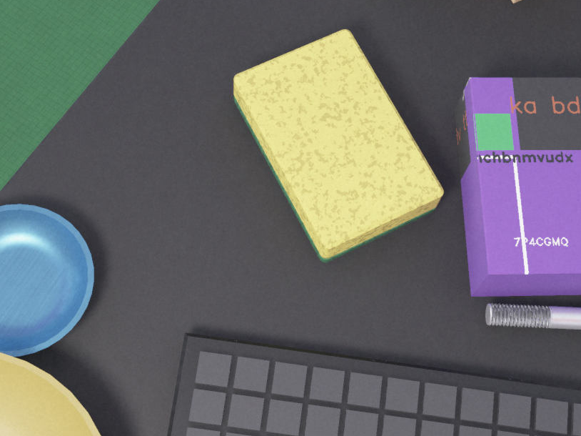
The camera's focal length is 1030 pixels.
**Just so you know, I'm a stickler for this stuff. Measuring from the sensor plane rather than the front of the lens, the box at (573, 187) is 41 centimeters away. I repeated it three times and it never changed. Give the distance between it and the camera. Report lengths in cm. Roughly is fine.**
41

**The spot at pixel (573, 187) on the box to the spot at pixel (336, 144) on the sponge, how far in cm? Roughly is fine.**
10

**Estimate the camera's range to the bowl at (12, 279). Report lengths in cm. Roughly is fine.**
41

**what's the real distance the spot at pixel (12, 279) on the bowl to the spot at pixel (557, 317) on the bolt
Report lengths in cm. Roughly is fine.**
22

